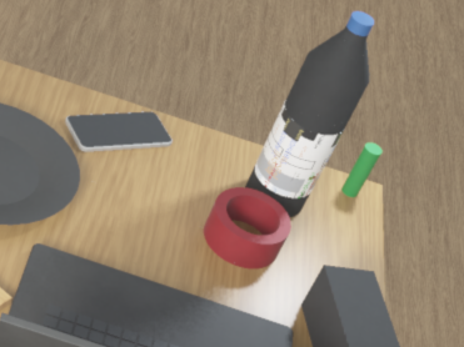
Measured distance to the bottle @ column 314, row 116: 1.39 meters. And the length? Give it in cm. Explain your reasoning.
Depth = 139.0 cm (as stated)
Endpoints: (273, 197), (365, 14)
Apparent size = √((365 − 273)² + (197 − 14)²) = 205 px
Focal length ≈ 1140 px
True size = depth × apparent size / focal length = 139.0 × 205 / 1140 = 25.0 cm
